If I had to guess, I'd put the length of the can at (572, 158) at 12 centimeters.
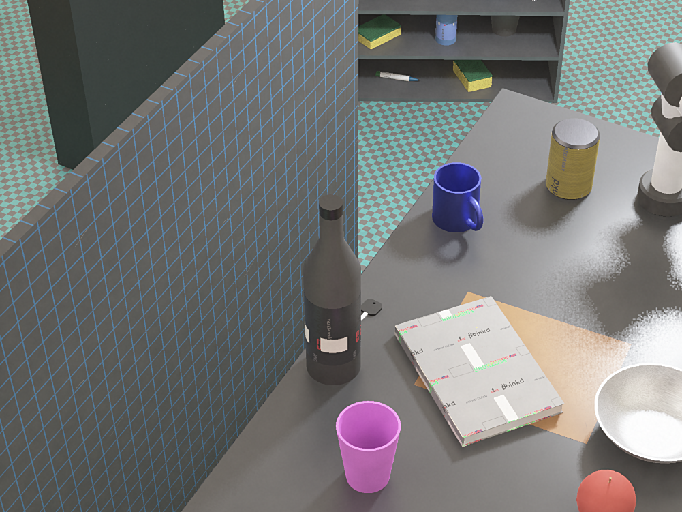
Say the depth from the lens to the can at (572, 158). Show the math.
Actual size: about 12.6 cm
Opposite edges: (566, 199), (578, 119)
Apparent size = sqrt((578 - 566)^2 + (199 - 119)^2) = 81 px
Focal length: about 1450 px
Depth = focal length * actual size / apparent size = 1450 * 12.6 / 81 = 225.6 cm
